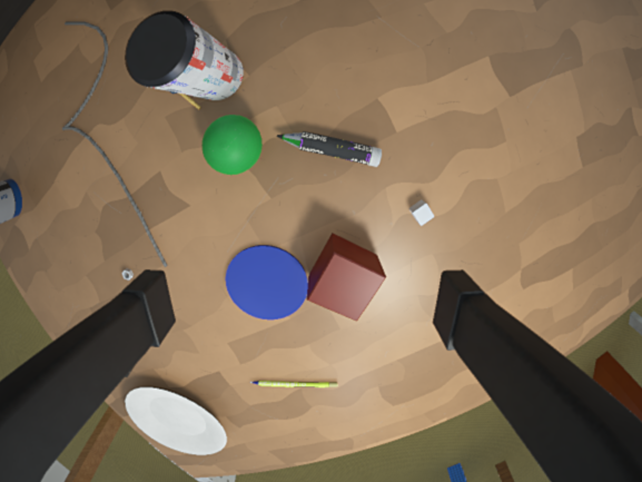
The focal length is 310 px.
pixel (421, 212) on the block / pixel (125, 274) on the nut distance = 36.4cm
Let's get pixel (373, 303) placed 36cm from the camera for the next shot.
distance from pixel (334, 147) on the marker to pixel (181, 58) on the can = 16.4cm
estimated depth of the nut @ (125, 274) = 34.9cm
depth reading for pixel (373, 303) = 36.4cm
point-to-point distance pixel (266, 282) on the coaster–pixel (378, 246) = 13.2cm
